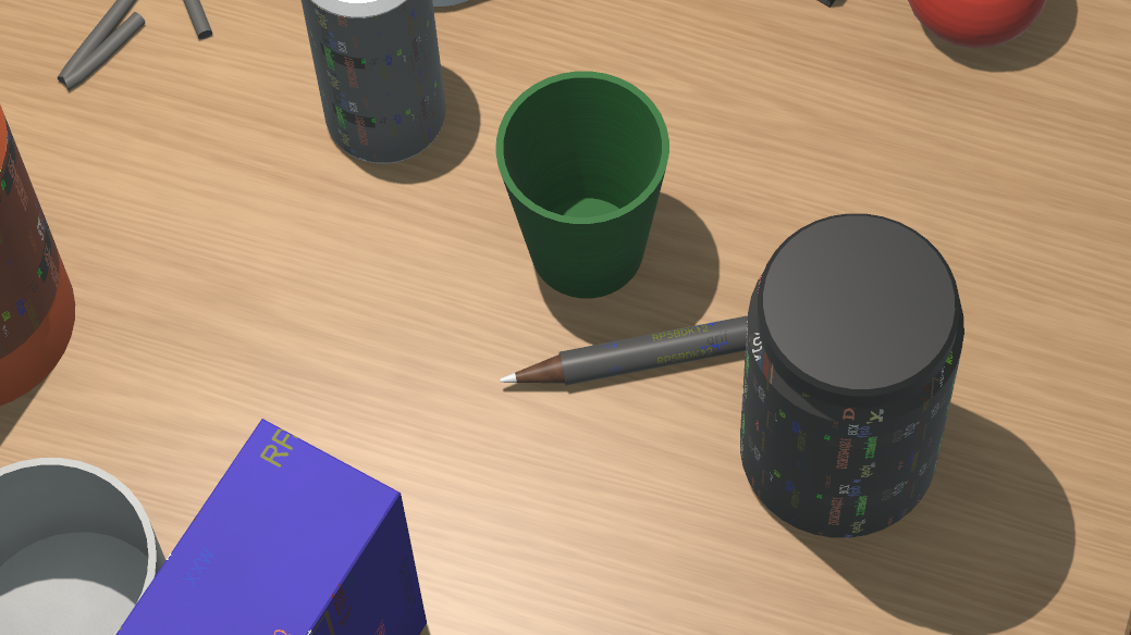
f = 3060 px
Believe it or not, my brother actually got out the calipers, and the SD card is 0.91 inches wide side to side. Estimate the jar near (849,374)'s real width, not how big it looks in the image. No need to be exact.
Close to 3 inches.
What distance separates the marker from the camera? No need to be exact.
Approximately 51 inches.
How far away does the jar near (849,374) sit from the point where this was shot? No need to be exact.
45 inches or so.
